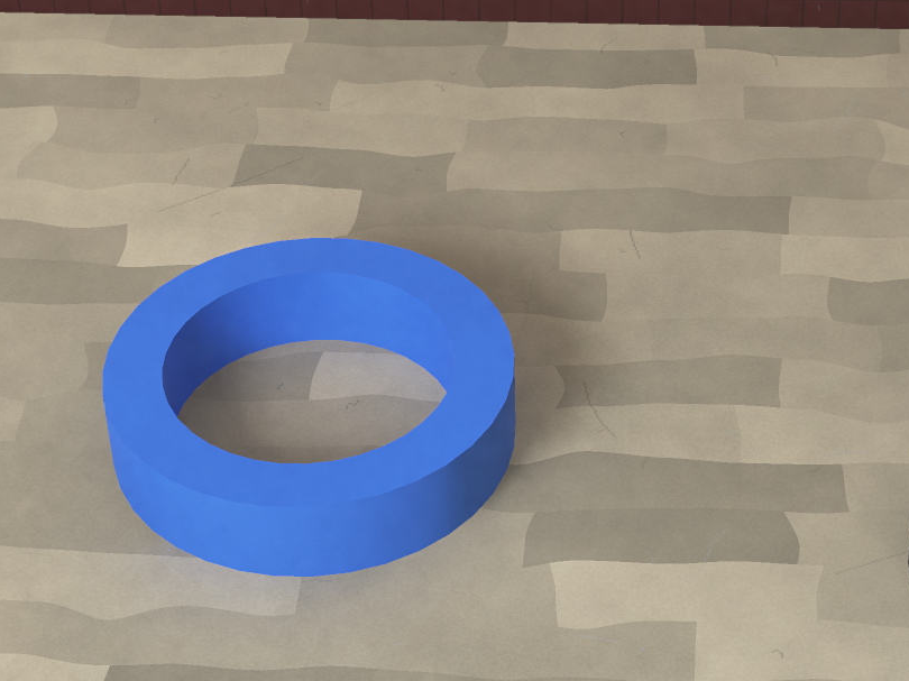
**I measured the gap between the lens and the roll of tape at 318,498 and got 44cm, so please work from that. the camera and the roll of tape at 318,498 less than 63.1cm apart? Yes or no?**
yes

